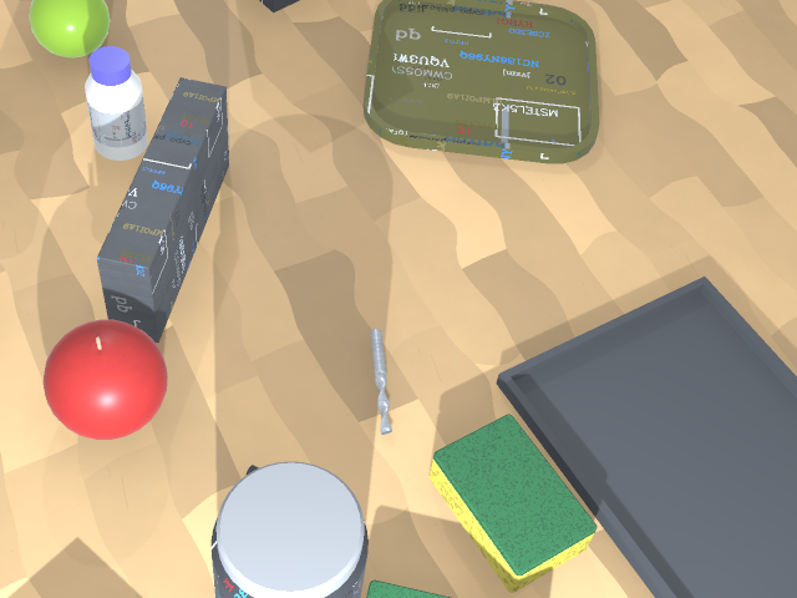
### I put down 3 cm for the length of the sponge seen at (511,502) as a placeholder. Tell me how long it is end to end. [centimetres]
10

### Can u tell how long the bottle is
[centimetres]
9.3

